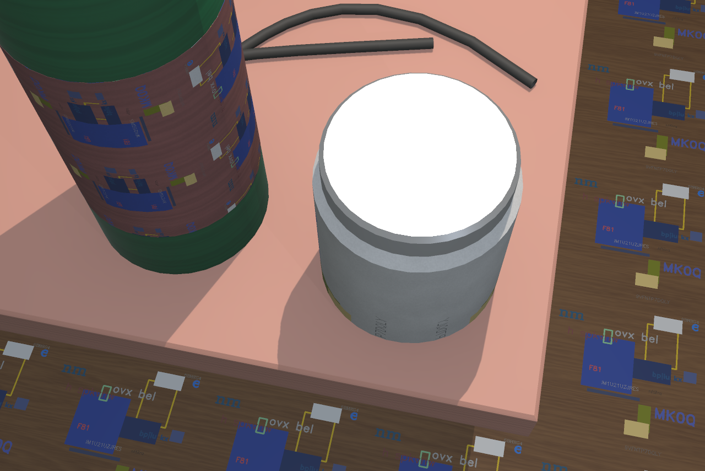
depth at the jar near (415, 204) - 35cm
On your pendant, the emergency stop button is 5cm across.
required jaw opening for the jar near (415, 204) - 8cm
